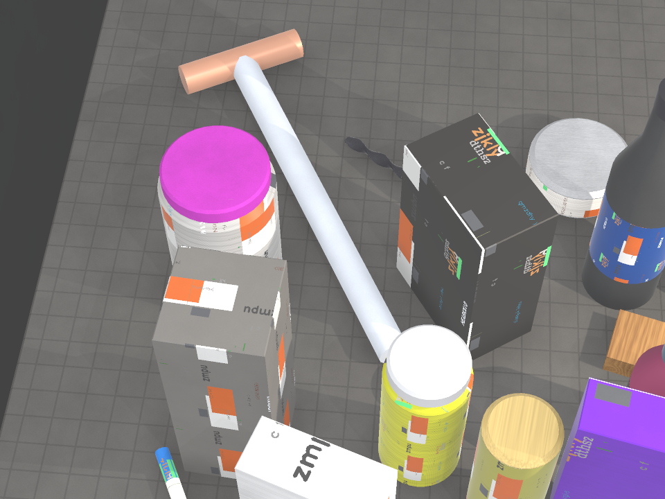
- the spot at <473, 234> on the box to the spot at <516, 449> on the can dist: 149 millimeters
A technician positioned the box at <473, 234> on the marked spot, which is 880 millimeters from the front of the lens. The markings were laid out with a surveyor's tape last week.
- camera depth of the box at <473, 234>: 880 millimeters
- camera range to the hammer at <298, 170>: 1084 millimeters
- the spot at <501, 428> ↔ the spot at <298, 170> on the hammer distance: 342 millimeters
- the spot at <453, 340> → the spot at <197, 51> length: 464 millimeters
